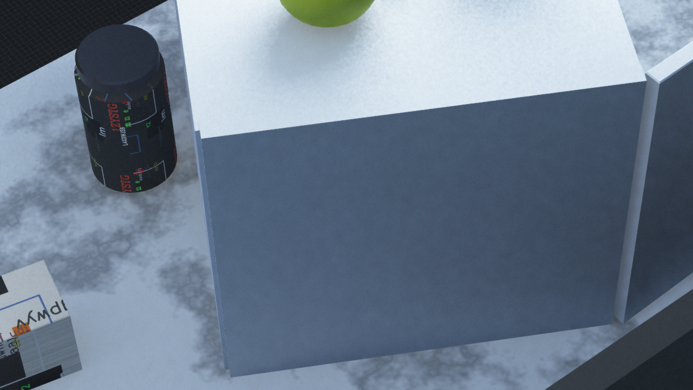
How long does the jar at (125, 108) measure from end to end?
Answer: Estimated 0.15 m.
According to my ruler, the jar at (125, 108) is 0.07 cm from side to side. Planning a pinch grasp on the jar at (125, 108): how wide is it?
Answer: 0.07 cm can't be right. It looks like about 0.07 m.
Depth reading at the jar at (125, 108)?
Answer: 1.57 m.
